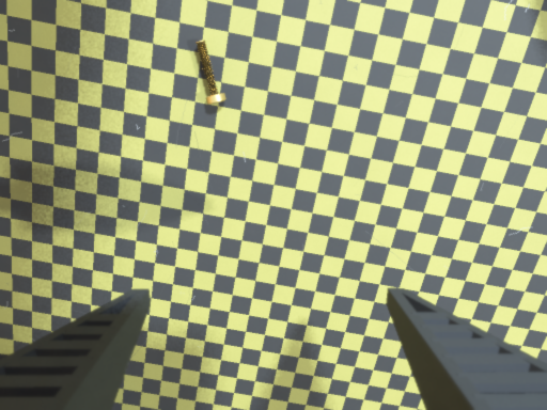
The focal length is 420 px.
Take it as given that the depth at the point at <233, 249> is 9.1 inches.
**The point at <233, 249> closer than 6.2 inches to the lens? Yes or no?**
No.

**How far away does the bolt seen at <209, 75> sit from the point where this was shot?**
About 7.7 inches.

